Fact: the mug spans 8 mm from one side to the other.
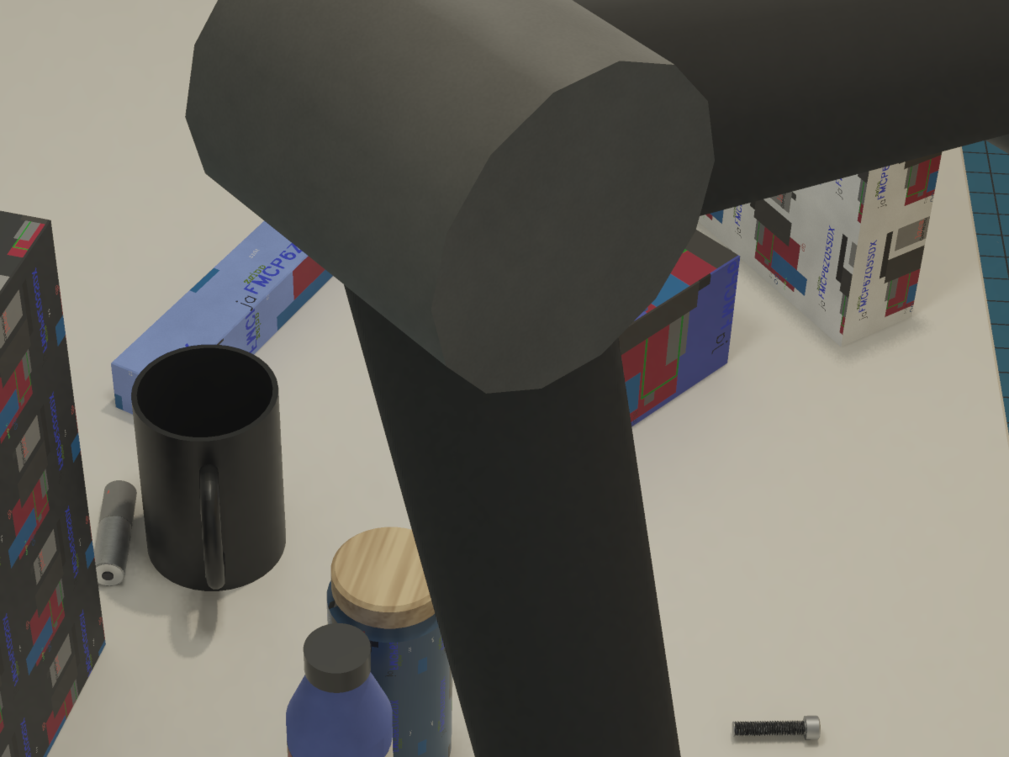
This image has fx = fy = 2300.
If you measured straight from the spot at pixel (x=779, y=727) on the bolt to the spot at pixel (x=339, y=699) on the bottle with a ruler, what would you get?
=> 27 centimeters.
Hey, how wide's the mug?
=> I think there's been a mix-up: it looks like 8 centimeters, not 8 mm.
